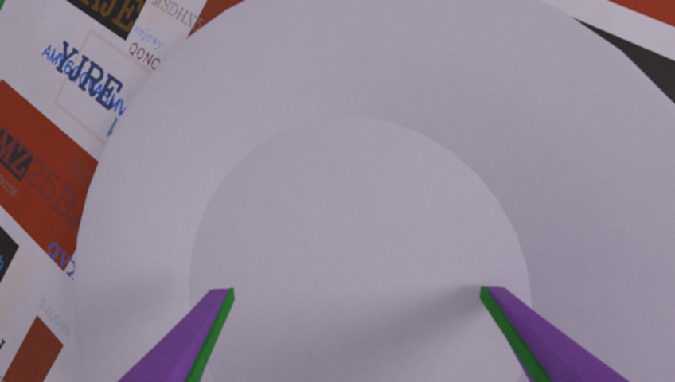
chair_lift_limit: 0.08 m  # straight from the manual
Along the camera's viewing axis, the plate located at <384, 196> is 0.14 m out.
